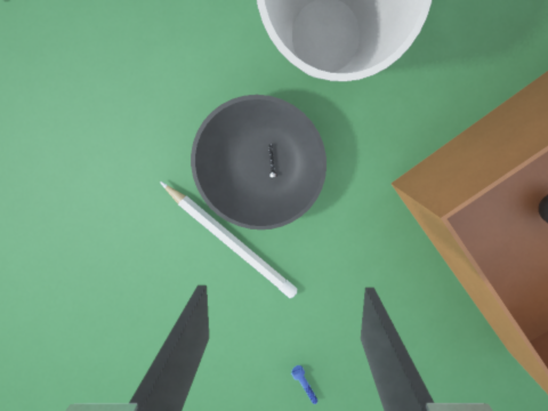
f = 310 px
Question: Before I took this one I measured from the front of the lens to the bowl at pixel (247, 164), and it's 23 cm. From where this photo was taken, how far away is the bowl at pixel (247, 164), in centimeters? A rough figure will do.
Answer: That's 23 cm.

